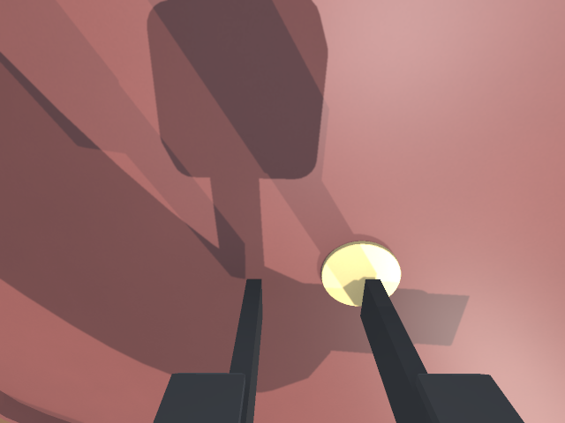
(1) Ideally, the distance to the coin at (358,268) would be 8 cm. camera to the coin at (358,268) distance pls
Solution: I'd say 9 cm.
